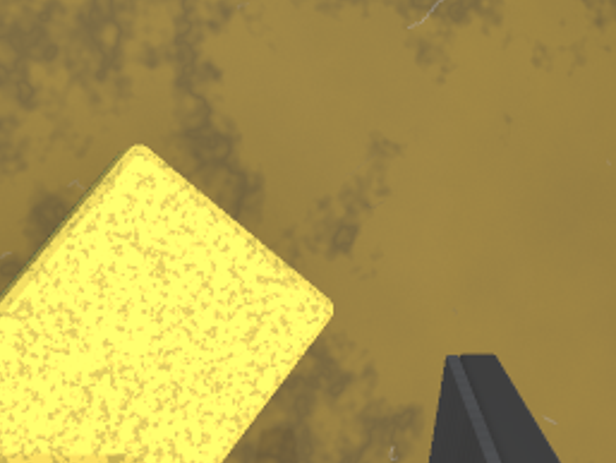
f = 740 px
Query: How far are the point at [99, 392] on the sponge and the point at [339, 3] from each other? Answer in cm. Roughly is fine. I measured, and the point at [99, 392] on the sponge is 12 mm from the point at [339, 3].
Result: About 12 cm, going by the photo. Is 12 mm a typo?
